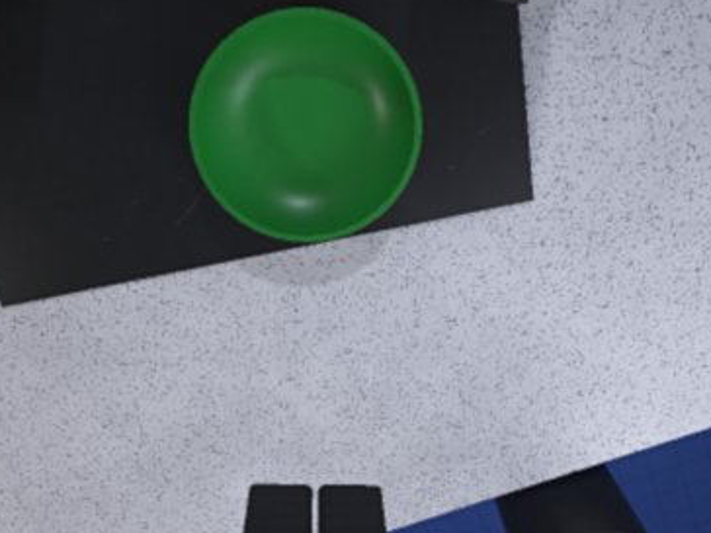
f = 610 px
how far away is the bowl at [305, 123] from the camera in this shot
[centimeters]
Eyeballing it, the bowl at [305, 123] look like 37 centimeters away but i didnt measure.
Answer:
~29.4 centimeters
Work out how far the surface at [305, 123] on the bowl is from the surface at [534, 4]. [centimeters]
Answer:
~11.8 centimeters
